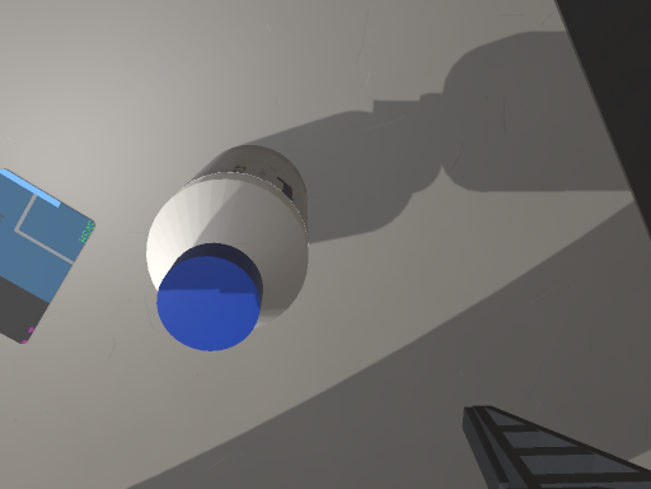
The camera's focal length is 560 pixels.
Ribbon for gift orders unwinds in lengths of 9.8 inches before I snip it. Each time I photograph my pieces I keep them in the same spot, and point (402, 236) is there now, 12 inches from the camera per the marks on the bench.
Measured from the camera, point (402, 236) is 12 inches away.
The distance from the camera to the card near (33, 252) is 11.8 inches.
